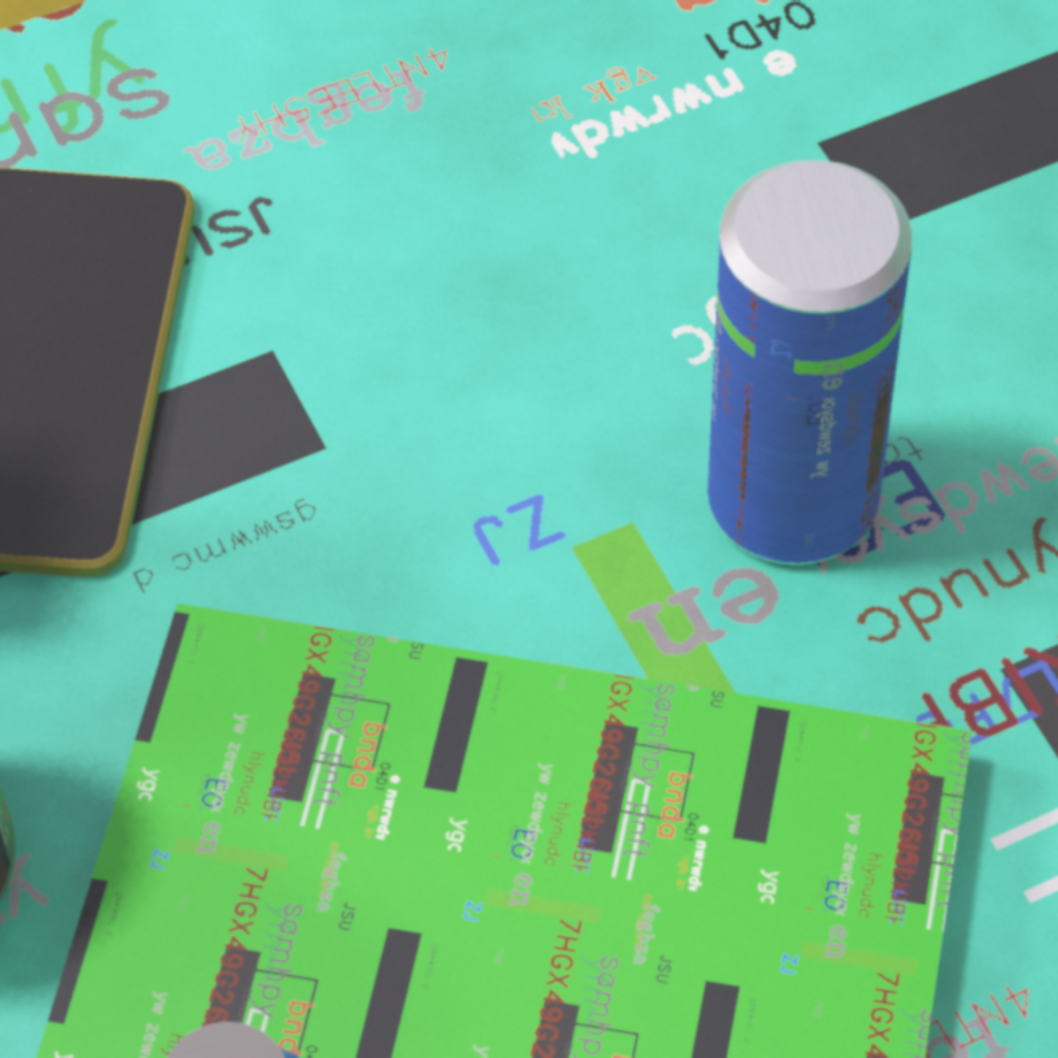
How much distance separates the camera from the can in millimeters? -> 904
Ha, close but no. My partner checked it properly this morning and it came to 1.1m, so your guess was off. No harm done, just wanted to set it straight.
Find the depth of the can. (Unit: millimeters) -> 1100
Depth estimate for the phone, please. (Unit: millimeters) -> 1236
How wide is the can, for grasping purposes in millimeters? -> 63
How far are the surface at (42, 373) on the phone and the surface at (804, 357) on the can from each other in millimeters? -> 315
